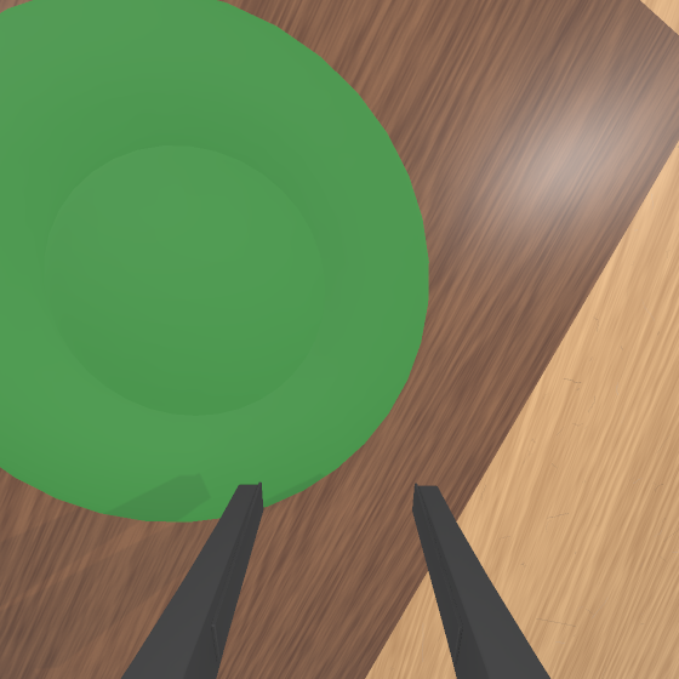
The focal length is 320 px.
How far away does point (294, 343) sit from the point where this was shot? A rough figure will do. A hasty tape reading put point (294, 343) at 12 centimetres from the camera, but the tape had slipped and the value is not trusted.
About 14 centimetres
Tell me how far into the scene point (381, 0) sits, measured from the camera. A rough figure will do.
About 13 centimetres
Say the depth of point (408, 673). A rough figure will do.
About 19 centimetres
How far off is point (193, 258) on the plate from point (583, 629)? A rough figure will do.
About 31 centimetres
